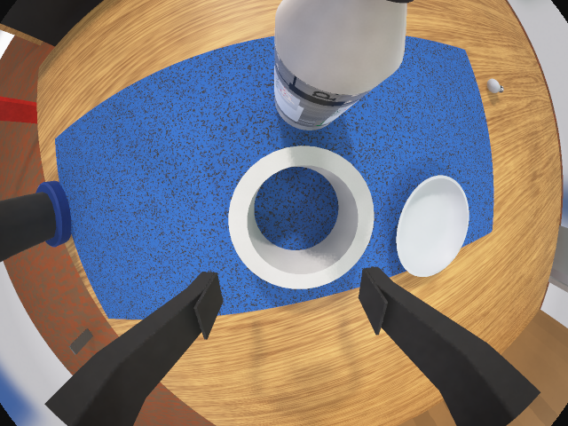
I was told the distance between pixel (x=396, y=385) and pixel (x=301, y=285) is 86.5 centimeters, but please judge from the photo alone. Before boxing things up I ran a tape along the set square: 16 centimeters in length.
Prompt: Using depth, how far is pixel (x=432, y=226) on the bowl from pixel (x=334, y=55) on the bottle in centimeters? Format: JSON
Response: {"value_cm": 21}

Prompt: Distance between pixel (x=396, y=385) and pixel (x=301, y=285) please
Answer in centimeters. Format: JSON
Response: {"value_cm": 35}

